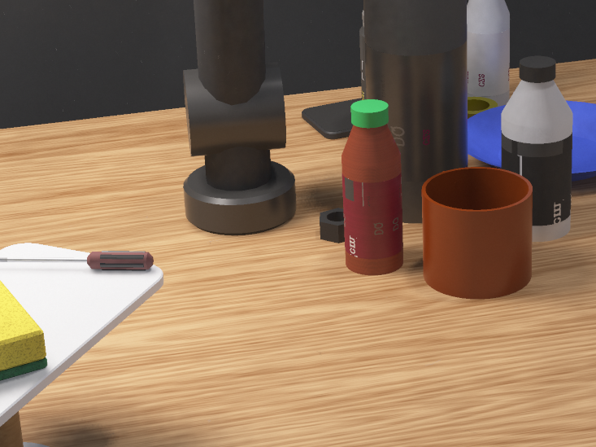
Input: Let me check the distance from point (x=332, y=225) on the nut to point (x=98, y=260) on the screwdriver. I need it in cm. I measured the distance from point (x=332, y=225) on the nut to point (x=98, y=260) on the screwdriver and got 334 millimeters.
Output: I get 33.4 cm.
